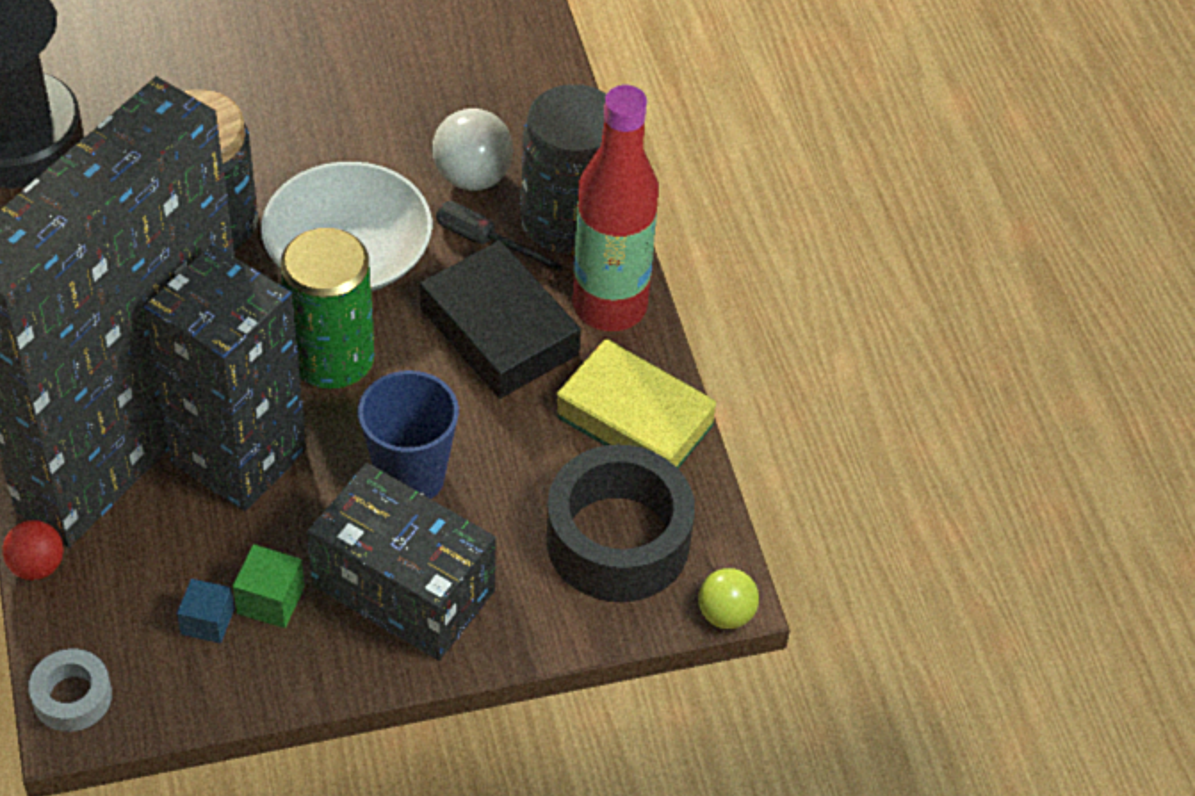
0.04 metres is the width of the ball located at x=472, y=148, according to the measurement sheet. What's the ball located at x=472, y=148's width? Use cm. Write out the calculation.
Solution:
True size = 4.0 cm (from the question)
There's nothing to calculate: the width is 4.0 cm.
